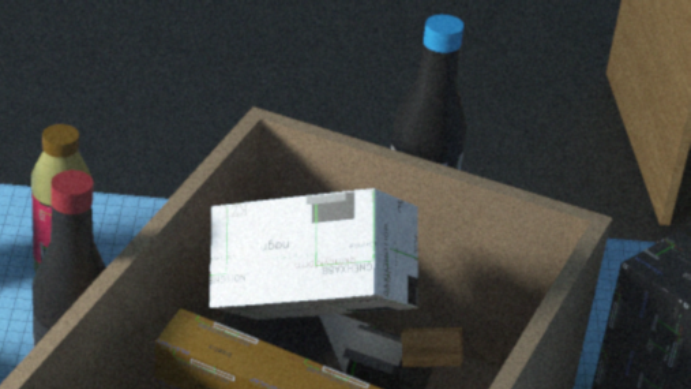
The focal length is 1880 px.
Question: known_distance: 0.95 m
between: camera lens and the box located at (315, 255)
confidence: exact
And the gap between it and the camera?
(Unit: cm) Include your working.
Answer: Depth = 95.0 cm (from the question)
So the depth is 95.0 cm.
